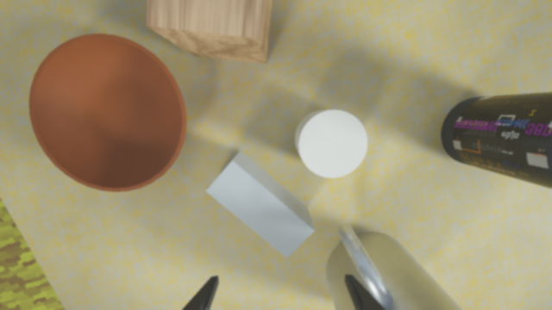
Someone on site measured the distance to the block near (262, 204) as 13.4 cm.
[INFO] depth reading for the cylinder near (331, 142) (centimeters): 13.1
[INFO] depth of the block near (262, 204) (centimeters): 13.4
